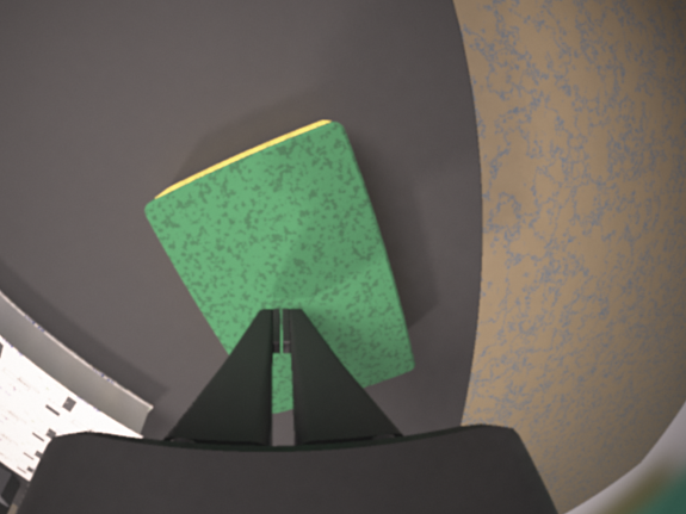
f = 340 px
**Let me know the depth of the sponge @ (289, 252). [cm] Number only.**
11.2

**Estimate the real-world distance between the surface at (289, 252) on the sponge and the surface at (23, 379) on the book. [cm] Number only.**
17.1

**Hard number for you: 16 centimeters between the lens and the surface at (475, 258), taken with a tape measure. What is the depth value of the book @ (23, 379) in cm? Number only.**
12

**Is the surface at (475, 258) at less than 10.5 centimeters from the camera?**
nope

